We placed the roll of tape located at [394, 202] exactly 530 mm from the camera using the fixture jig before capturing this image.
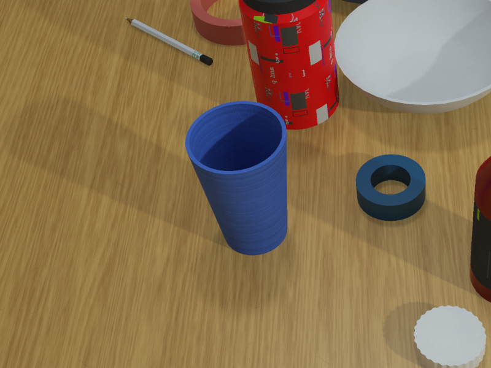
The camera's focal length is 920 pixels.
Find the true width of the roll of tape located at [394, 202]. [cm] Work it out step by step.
Depth ≈ 53.0 cm (your figure)
Endpoints: (356, 187), (425, 187)
Span in pixels = 425 - 356 = 69 px
True span = depth * span in pixels / focal length = 53.0 * 69 / 920 = 4.0 cm
